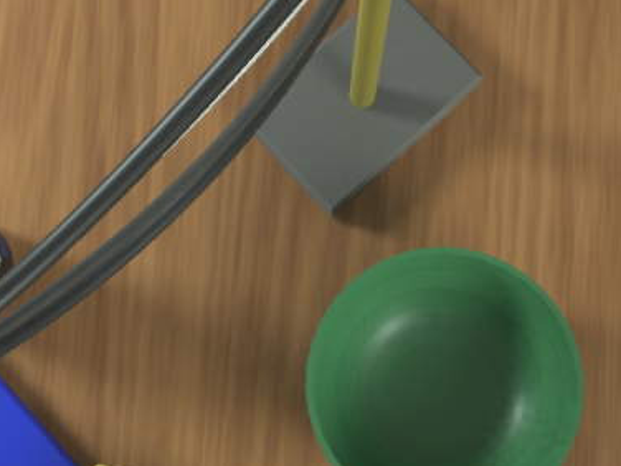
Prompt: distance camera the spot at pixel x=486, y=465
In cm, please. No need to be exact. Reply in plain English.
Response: About 76cm.

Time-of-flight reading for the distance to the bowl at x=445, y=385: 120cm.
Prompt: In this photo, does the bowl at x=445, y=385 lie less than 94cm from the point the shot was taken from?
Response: no

